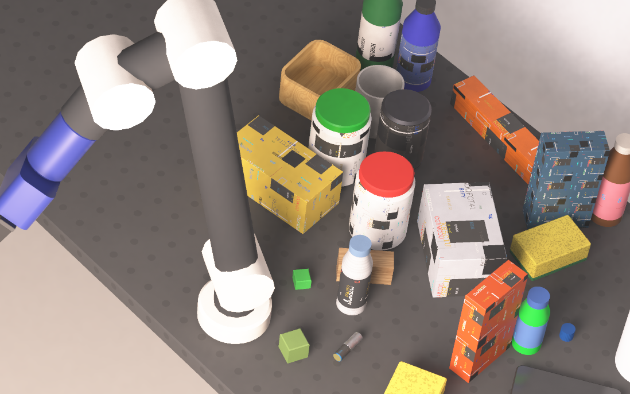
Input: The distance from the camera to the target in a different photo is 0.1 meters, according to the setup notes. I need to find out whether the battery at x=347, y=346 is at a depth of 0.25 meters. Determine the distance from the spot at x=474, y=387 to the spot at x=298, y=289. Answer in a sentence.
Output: Going straight from the spot at x=474, y=387 to the spot at x=298, y=289 covers 0.29 meters.
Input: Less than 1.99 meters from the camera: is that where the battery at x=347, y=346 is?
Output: no
